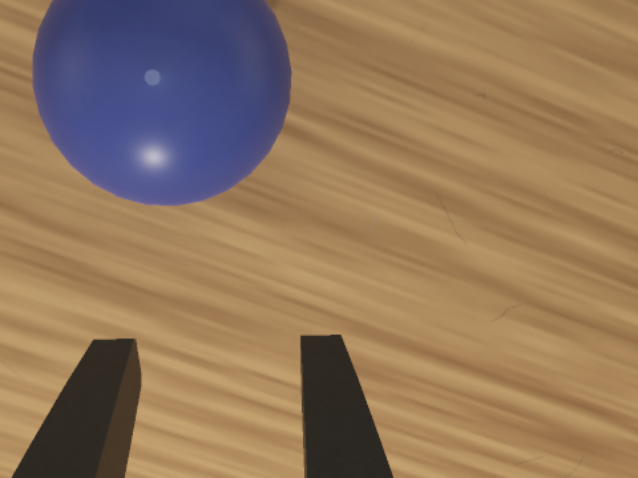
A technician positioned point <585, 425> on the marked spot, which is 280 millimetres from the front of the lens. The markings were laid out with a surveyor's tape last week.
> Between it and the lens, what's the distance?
280 millimetres
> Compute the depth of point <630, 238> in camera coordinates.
about 268 millimetres
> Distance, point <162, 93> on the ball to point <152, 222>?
about 82 millimetres
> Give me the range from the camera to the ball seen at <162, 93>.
about 172 millimetres
